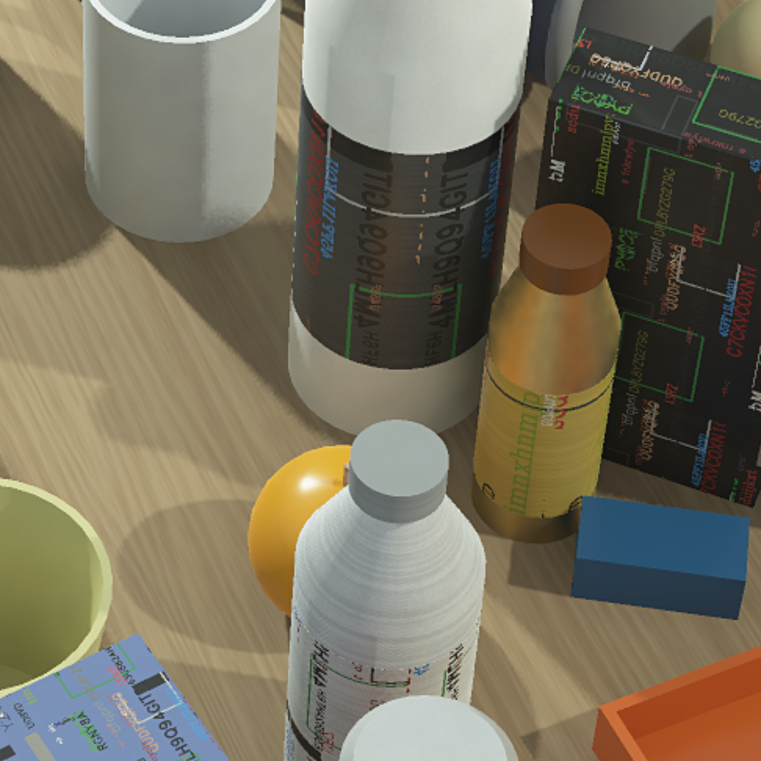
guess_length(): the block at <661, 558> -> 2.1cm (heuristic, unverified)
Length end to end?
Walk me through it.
Distance ≈ 118.4 cm
Edge pixels: (577, 546), (746, 569)
Span in pixels = sqrt((746 - 577)^2 + (569 - 546)^2) = 171 px
Focal length ≈ 3400 px
Real span = distance * span in pixels / focal length = 118.4 * 171 / 3400 = 6.0 cm
